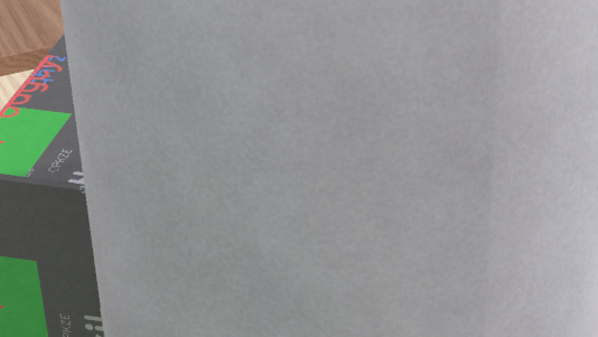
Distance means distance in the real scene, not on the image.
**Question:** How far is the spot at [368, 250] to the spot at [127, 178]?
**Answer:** 0.038 metres

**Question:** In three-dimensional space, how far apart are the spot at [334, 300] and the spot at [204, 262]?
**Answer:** 0.02 metres

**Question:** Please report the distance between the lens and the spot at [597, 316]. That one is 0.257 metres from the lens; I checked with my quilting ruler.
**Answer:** 0.257 metres

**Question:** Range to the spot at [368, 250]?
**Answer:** 0.218 metres

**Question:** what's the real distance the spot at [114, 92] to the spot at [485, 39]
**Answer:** 0.054 metres

